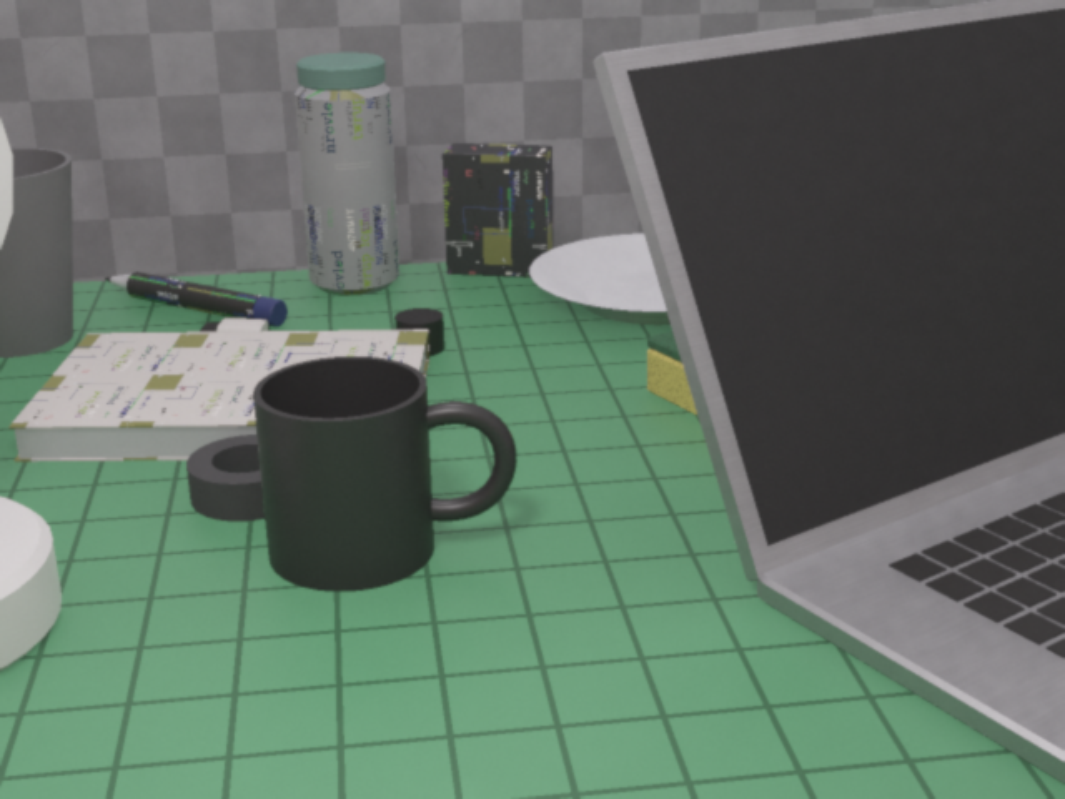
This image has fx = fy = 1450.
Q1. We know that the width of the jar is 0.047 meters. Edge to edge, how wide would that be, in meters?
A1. 0.047

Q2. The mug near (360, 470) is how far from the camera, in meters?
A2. 0.468

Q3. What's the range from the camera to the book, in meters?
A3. 0.612

